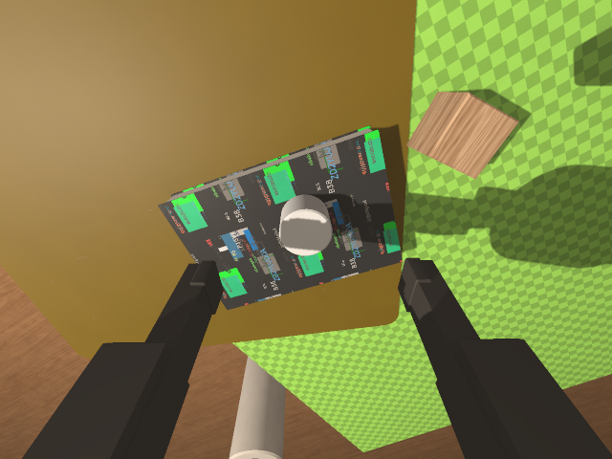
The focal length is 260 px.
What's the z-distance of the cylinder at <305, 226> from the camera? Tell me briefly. The cylinder at <305, 226> is at a depth of 18 cm.
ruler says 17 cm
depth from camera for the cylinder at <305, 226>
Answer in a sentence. Relative to the camera, the cylinder at <305, 226> sits at a depth of 17 cm.
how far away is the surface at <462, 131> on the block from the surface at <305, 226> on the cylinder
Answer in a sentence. As the crow flies, the surface at <305, 226> on the cylinder to the surface at <462, 131> on the block is 11 cm.
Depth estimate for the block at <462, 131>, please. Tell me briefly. The block at <462, 131> is at a depth of 16 cm.
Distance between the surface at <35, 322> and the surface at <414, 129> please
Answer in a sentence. From the surface at <35, 322> to the surface at <414, 129> it is 170 cm.
